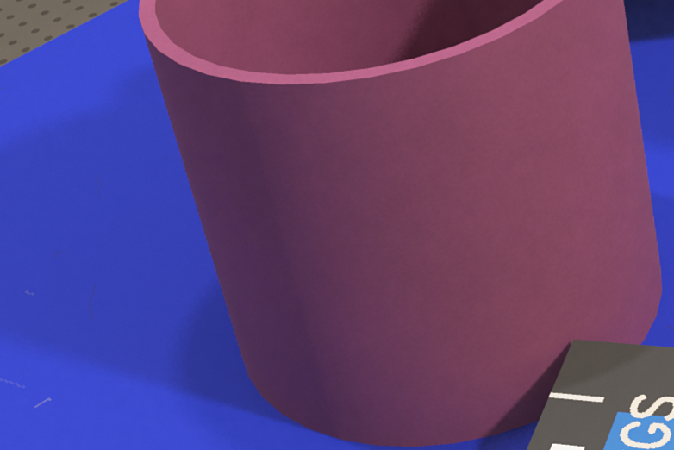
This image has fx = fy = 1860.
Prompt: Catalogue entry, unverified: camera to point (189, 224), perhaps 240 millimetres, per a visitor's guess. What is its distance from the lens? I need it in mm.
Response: It's roughly 420 millimetres from the lens.

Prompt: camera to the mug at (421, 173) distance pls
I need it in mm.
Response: The camera is 308 millimetres from the mug at (421, 173).

